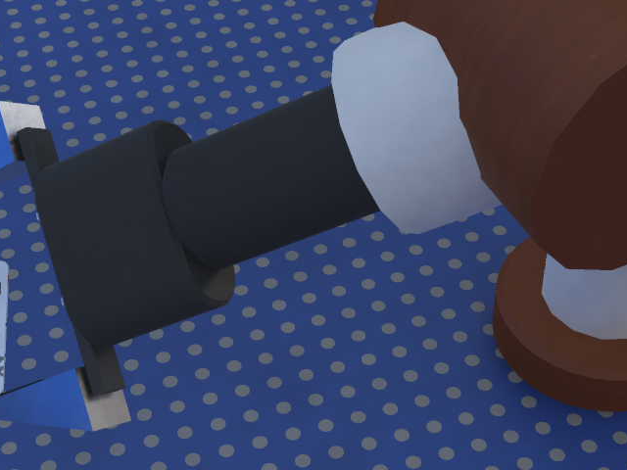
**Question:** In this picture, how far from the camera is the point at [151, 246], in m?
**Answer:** 0.468 m.

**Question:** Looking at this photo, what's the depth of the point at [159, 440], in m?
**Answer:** 0.712 m.

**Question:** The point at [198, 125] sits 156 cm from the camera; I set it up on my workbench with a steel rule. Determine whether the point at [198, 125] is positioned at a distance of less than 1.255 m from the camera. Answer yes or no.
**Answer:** No.

